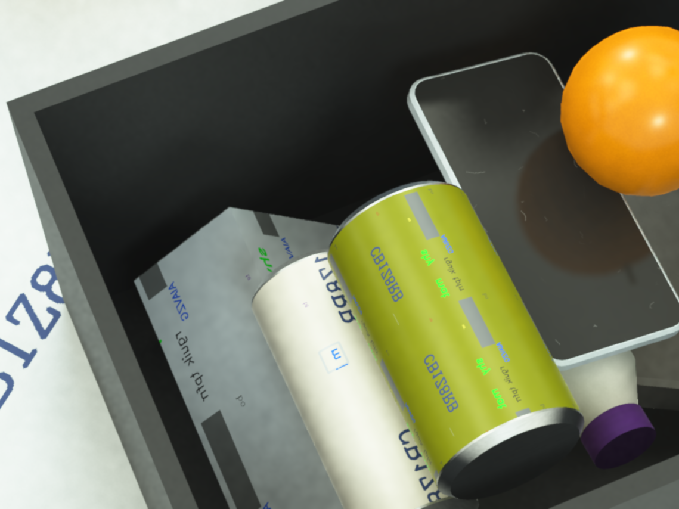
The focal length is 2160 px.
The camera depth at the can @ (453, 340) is 34.1 inches.
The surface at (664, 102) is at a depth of 35.9 inches.
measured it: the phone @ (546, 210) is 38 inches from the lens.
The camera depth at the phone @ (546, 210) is 38 inches.
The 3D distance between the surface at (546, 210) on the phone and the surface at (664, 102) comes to 3.1 inches.
